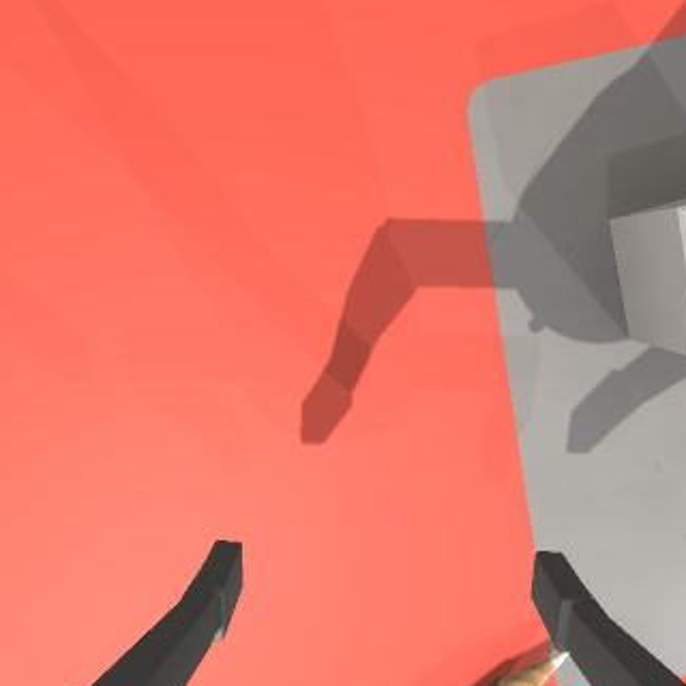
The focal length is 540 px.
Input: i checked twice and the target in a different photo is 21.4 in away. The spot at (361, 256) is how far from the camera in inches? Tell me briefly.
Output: Estimated at 7.6 in.
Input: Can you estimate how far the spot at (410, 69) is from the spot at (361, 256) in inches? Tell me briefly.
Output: Roughly 2.5 in in a straight line.
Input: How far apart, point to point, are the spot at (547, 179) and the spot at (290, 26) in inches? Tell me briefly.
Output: About 3.9 in, straight-line.
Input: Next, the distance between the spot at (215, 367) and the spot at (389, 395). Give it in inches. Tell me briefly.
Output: Just about 2.6 in.
